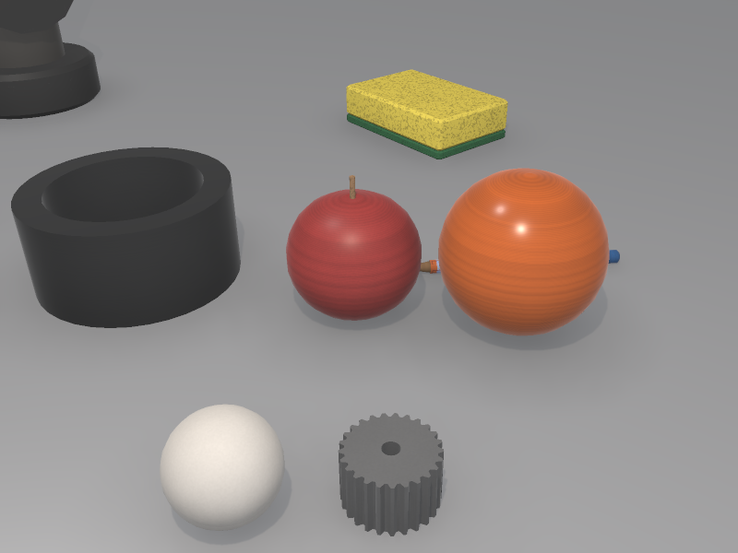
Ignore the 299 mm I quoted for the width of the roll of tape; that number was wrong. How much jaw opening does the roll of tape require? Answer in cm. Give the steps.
Distance ≈ 35.7 cm
Edge pixels: (24, 252), (236, 222)
Span in the image = √((236 − 24)² + (252 − 222)²) = 214 px
Focal length ≈ 750 px
True span = distance × span in the image / focal length = 35.7 × 214 / 750 = 10.2 cm
